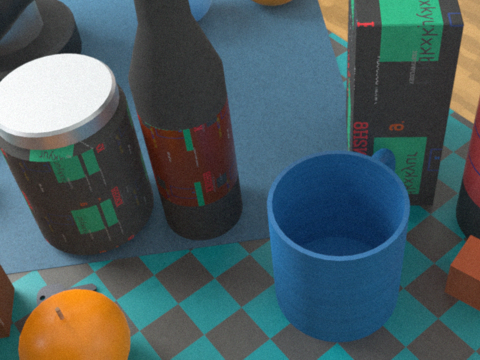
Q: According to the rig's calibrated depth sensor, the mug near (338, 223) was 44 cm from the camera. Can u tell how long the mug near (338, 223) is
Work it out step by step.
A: Distance = 44.0 cm, as given
Edges: (336, 150), (344, 342)
Size in the image = sqrt((344 - 336)**2 + (342 - 150)**2) = 192 px
Focal length ~ 680 px
Actual size = distance * size in the image / focal length = 44.0 * 192 / 680 = 12.4 cm
